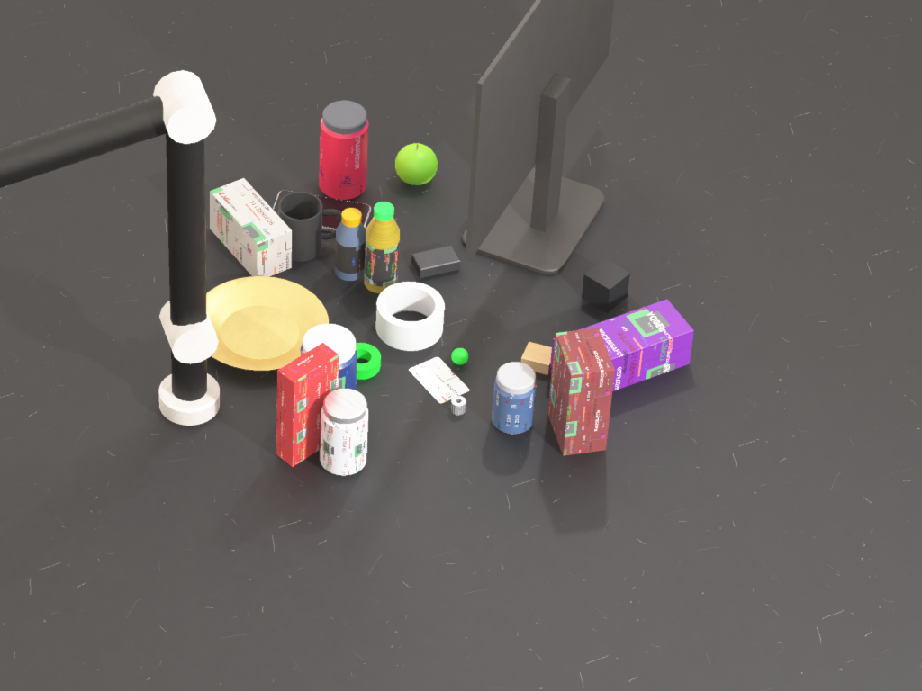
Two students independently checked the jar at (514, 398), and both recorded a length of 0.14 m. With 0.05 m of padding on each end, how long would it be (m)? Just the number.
0.24

